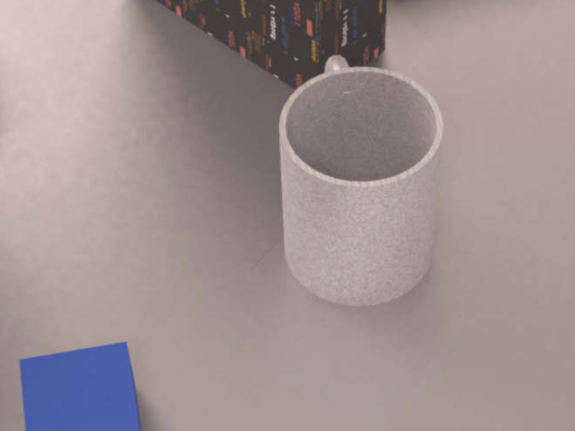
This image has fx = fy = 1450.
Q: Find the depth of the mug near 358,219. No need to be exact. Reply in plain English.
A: Close to 68 cm.
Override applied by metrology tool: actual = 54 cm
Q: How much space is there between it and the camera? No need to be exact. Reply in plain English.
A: 54 cm.
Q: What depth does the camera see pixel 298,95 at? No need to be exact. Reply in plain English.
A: 56 cm from the camera.
